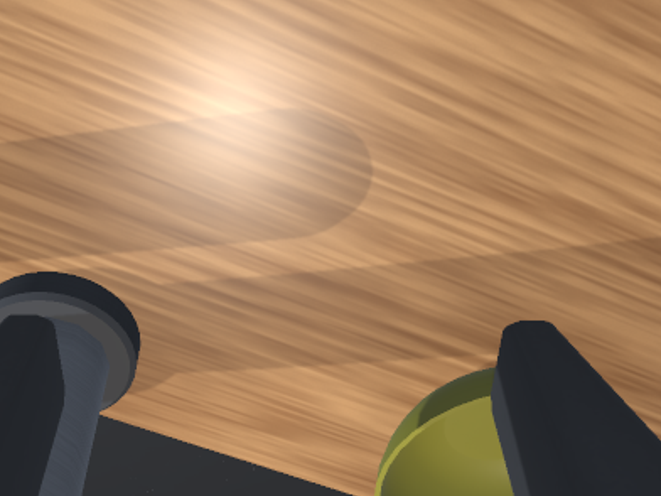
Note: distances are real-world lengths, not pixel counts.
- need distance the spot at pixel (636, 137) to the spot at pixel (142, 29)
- 234 mm
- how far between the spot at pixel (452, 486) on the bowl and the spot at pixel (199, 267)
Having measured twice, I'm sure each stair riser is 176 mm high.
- 214 mm
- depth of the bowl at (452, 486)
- 525 mm
